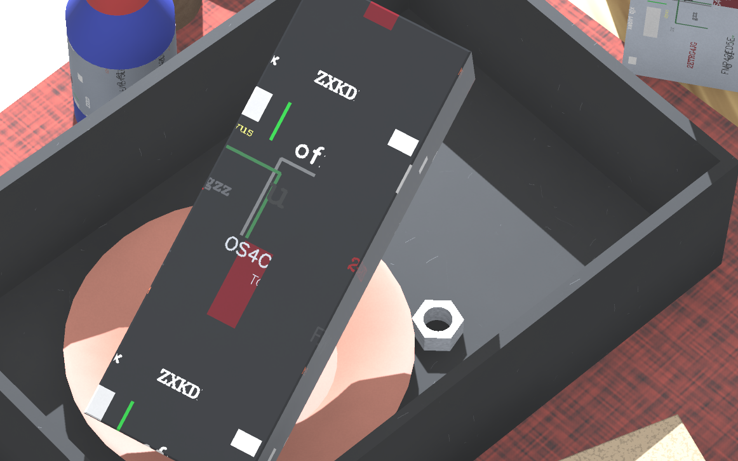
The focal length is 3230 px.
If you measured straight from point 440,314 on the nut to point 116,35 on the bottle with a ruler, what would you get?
Around 0.18 m.
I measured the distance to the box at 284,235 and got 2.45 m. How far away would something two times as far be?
4.9 m.
